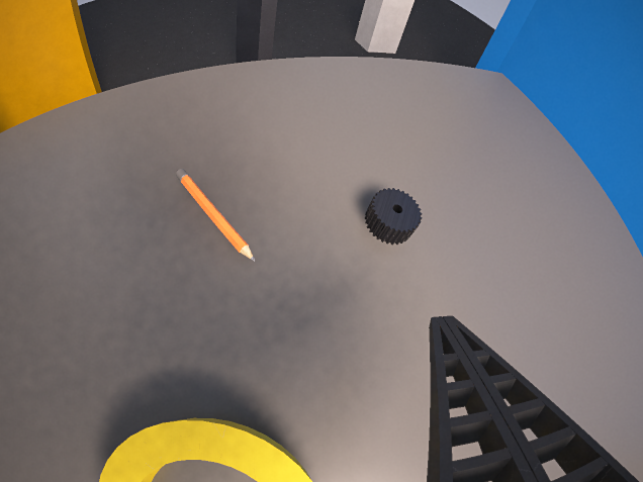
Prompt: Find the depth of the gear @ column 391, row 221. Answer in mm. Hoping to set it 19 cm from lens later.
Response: Its depth is about 197 mm.

